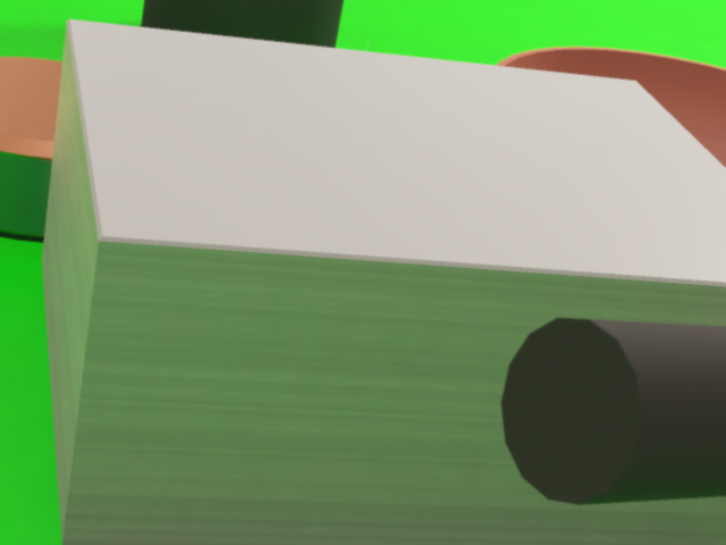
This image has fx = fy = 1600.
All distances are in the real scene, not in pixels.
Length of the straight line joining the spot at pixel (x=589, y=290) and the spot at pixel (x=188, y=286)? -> 92 mm.
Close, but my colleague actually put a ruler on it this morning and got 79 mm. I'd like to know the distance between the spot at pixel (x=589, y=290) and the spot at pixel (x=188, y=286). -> 79 mm.
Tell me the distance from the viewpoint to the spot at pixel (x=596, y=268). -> 315 mm.
